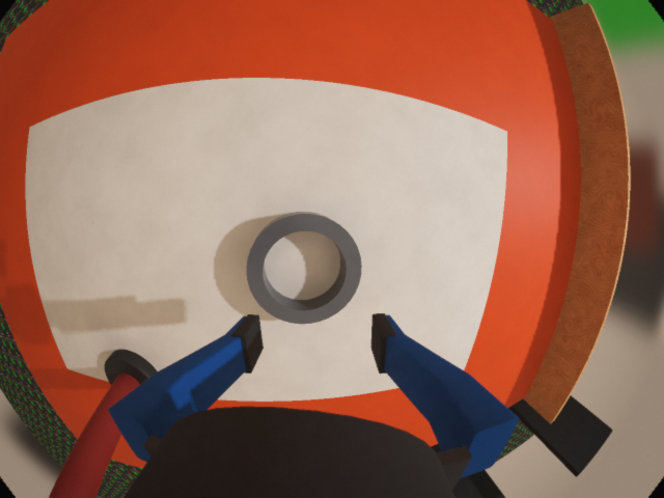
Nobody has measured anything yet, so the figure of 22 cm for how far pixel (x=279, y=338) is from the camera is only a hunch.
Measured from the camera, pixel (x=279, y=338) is 26 cm away.
